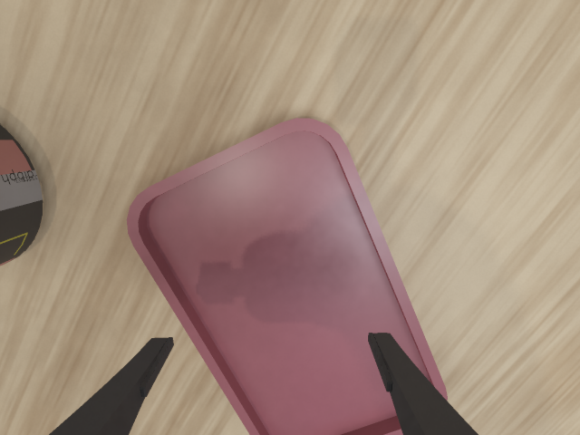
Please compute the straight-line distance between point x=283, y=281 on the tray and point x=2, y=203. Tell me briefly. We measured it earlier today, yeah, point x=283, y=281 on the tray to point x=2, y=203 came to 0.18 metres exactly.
Straight line: 0.18 metres.
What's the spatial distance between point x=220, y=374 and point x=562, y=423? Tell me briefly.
0.287 metres
